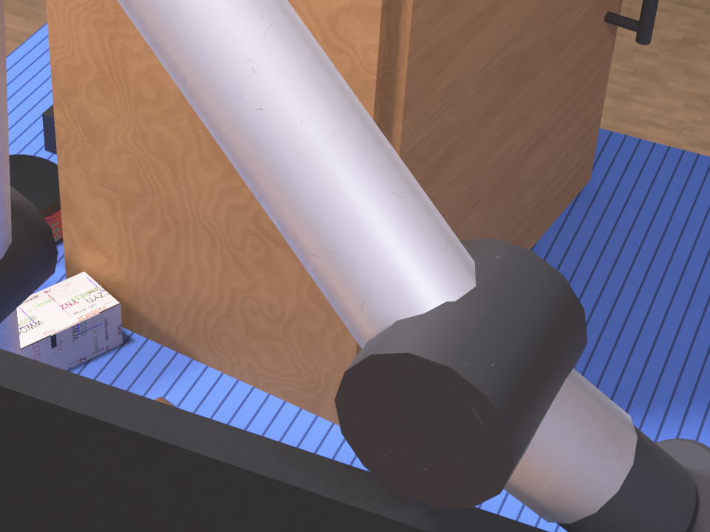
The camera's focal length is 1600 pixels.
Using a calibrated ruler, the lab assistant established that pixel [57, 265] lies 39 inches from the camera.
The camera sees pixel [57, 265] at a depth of 39 inches.
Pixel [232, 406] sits 35.4 inches from the camera.
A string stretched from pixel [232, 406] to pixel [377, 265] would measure 16.8 inches.
